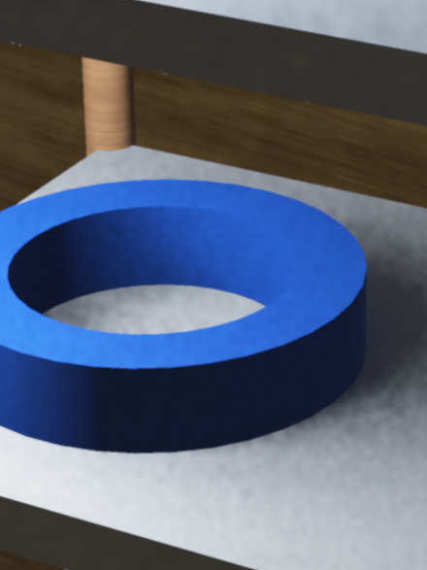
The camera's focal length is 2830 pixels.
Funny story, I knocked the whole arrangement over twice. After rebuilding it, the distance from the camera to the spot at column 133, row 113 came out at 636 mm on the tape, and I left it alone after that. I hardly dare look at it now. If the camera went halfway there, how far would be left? 318 mm
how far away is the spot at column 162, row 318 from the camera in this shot 561 mm
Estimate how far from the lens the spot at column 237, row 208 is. 565 mm
